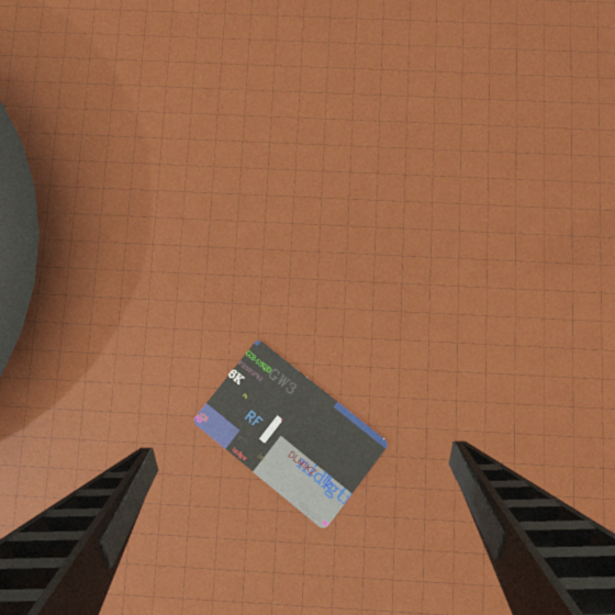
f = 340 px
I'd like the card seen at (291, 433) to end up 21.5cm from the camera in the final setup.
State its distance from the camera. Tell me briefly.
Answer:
Looks like 17.1cm.
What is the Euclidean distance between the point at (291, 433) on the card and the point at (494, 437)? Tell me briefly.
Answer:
About 10.3cm, straight-line.
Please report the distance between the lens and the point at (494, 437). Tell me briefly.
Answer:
Its depth is about 17cm.
